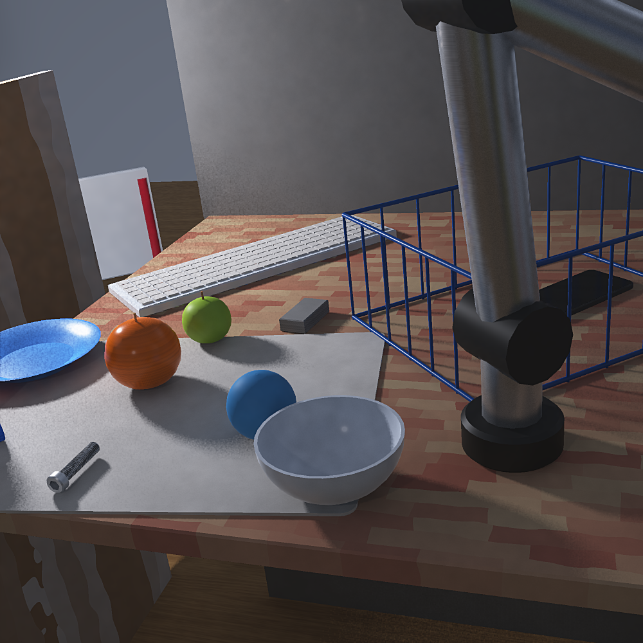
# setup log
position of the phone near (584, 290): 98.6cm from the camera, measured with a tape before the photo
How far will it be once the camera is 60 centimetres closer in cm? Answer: That would be 38.6 centimetres.
